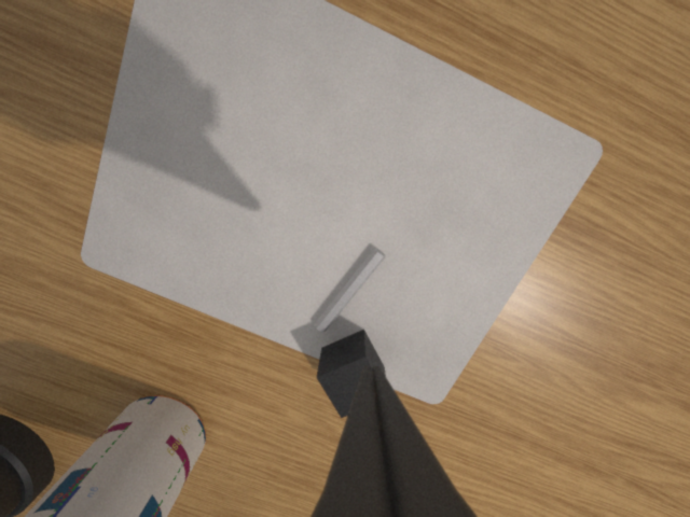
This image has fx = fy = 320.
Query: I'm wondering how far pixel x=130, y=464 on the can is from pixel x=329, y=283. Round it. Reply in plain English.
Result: A straight line from pixel x=130, y=464 on the can to pixel x=329, y=283 would be 16 cm long.
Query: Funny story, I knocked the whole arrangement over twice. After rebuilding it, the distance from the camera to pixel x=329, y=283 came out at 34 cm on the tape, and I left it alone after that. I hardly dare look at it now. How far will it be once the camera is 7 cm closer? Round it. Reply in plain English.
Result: That would be 27 cm.
